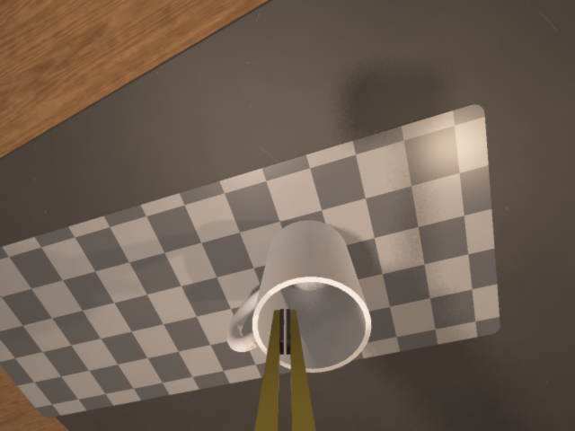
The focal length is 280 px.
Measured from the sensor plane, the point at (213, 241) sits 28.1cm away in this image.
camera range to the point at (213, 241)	28.1cm
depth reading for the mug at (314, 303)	26.9cm
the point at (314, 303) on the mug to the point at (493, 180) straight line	19.5cm
